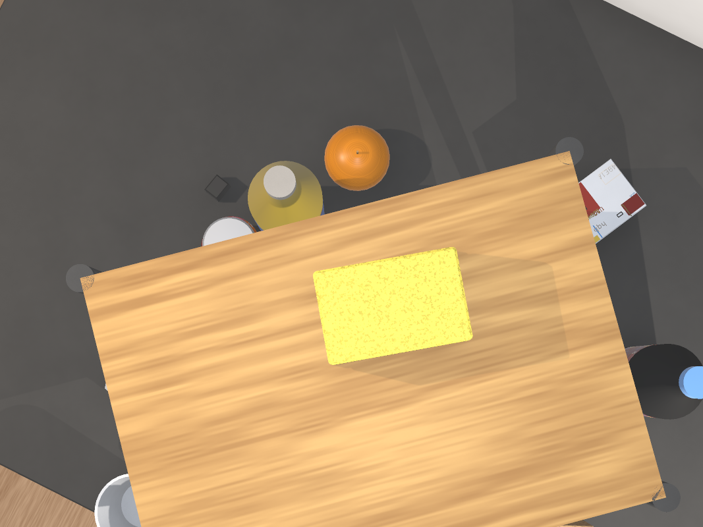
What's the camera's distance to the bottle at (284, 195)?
~1.218 metres

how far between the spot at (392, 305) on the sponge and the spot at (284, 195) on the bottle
~0.291 metres

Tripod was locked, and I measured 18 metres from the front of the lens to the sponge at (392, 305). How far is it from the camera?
It looks closer to 0.959 metres, so I'd double-check that 18 metres.

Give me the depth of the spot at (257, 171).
~1.523 metres

